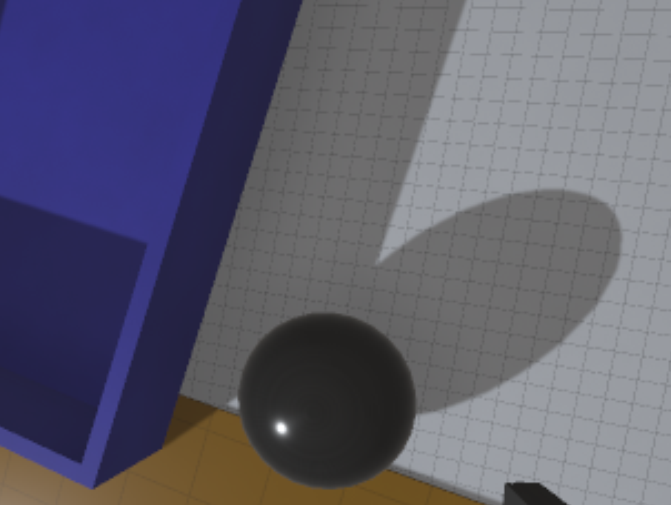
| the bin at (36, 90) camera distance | 28.7 cm. |
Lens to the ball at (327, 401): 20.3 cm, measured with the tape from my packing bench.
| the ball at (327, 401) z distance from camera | 20.3 cm. |
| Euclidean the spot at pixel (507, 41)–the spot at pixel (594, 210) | 7.9 cm. |
